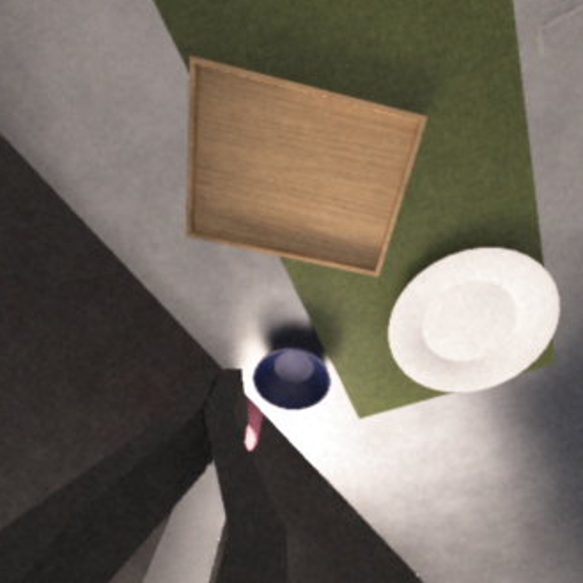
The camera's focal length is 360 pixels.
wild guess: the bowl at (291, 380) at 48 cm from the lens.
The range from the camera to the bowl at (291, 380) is 47.9 cm.
